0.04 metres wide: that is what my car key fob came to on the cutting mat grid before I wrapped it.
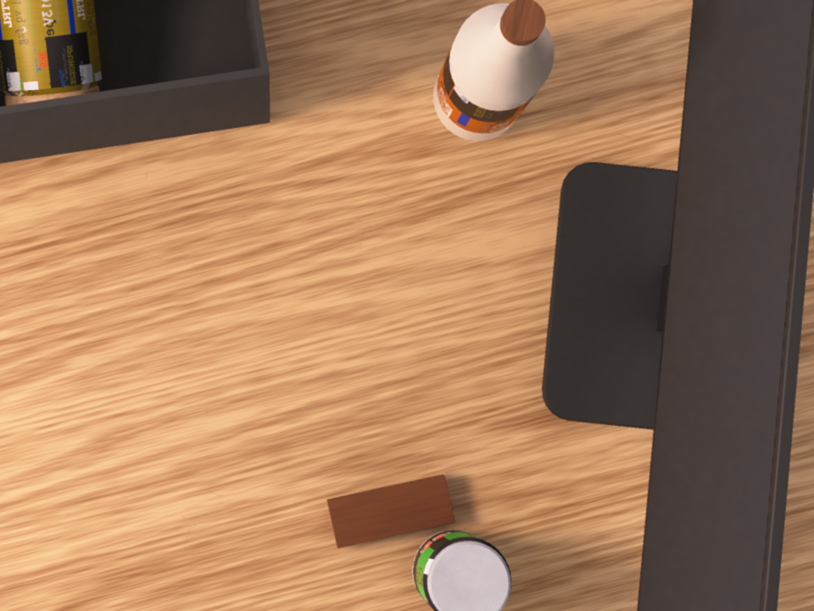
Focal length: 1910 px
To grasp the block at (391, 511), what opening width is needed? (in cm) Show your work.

Distance from the camera ≈ 158.0 cm
Endpoints: (385, 486), (396, 534)
Apparent size = √((396 - 385)² + (534 - 486)²) = 49 px
Physical size = distance from the camera · apparent size / focal length = 158.0 · 49 / 1910 = 4.1 cm
